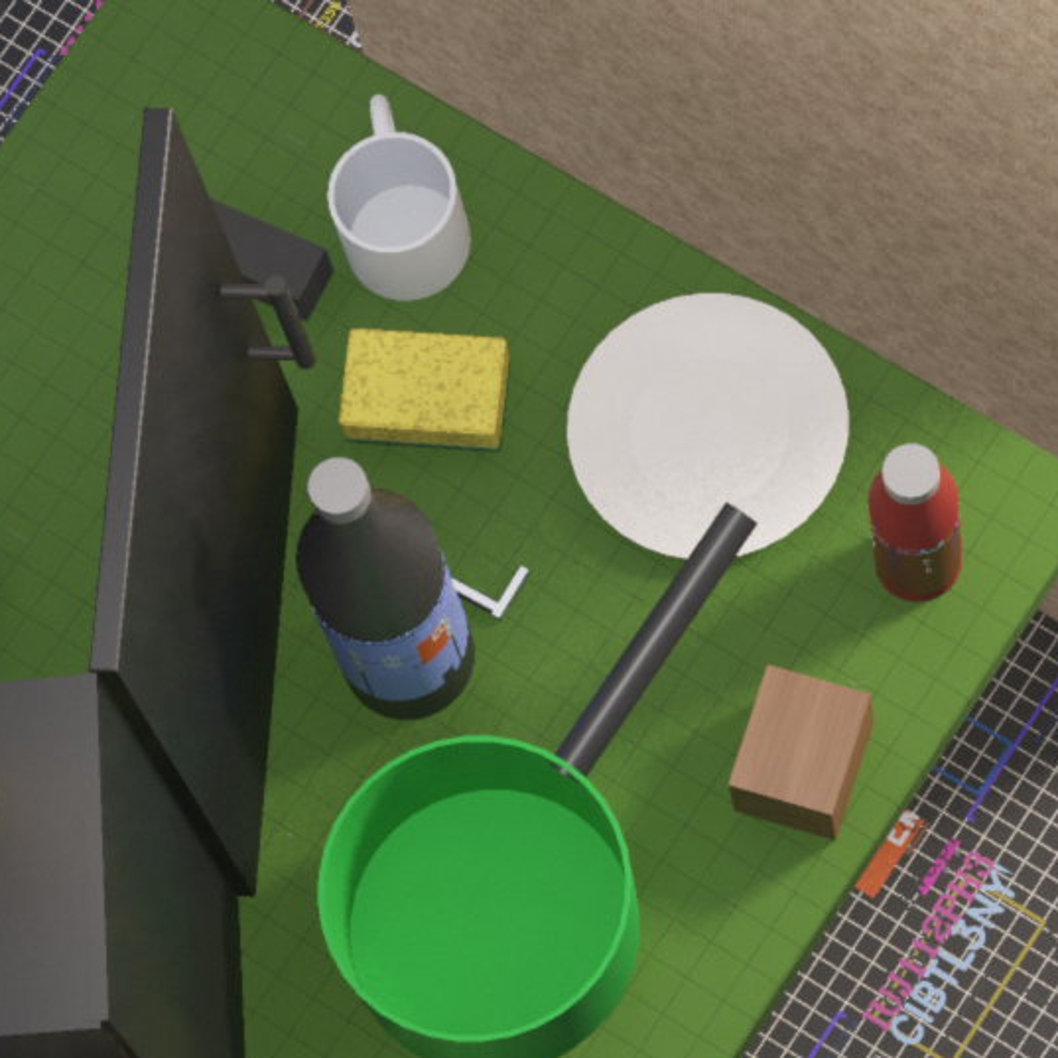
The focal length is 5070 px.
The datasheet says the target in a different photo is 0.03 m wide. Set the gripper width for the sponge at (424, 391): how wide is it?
It's about 0.09 m across.
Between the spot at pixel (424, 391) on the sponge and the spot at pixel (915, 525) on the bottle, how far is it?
The distance is about 0.32 m.
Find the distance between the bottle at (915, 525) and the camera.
2.73 m.
